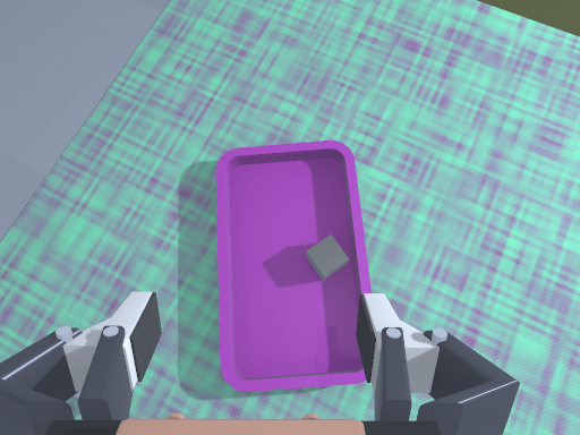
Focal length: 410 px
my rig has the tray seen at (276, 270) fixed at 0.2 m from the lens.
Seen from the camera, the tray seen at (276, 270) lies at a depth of 0.2 m.
